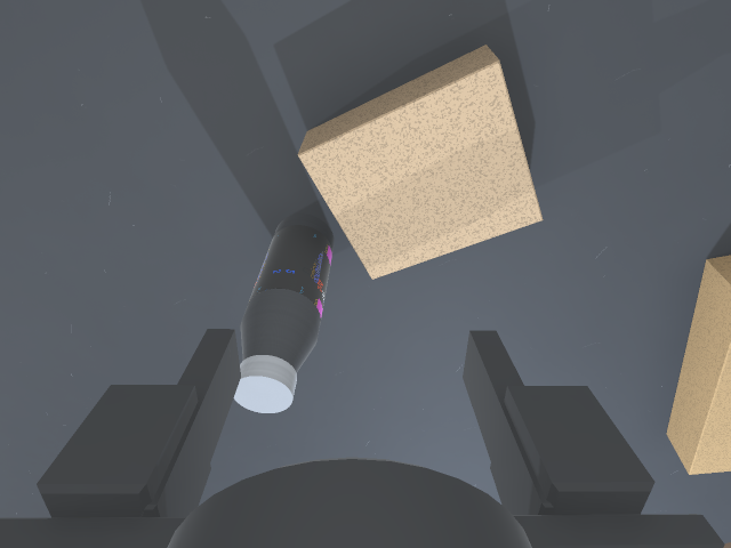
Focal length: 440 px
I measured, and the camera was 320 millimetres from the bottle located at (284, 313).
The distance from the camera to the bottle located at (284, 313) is 320 millimetres.
